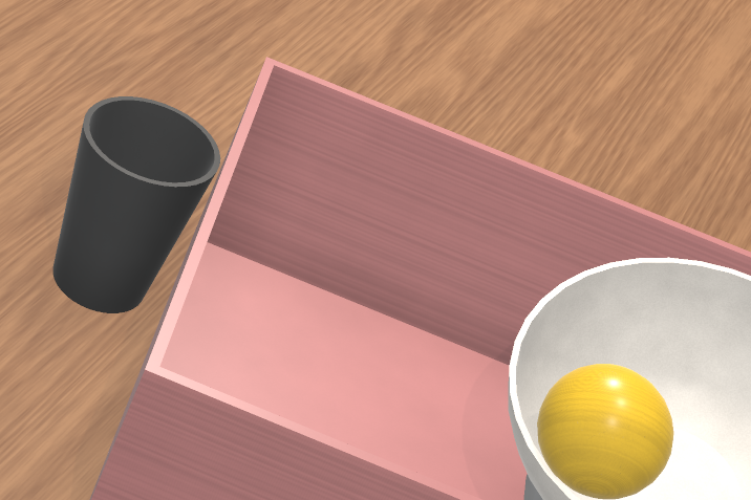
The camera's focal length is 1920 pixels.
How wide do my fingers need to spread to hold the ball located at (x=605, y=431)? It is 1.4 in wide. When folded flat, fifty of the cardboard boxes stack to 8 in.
1.4 in wide.
